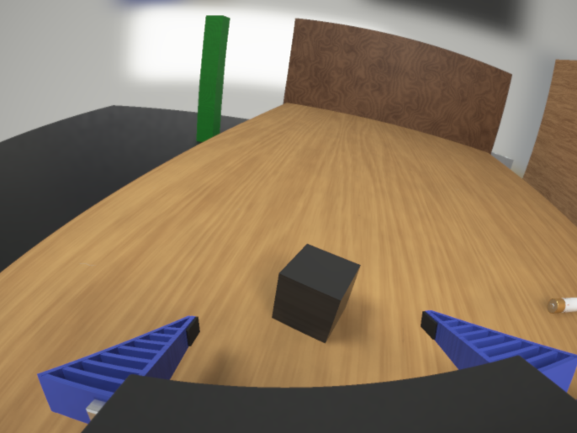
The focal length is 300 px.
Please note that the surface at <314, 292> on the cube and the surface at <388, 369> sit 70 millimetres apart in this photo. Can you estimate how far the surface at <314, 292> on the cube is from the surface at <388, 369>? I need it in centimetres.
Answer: 7 cm
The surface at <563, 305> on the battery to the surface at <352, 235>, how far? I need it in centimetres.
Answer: roughly 24.4 cm
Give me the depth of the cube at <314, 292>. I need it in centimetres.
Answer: roughly 16.7 cm
